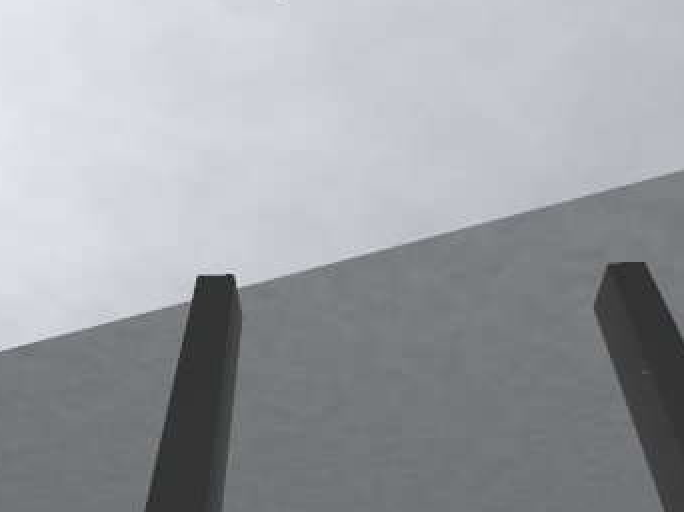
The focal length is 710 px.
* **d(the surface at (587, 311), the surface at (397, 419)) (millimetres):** 762
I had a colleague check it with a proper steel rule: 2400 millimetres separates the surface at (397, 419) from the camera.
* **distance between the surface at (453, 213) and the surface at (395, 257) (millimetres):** 1222
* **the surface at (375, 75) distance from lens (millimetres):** 460
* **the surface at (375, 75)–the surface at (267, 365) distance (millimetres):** 1749
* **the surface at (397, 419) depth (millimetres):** 2400
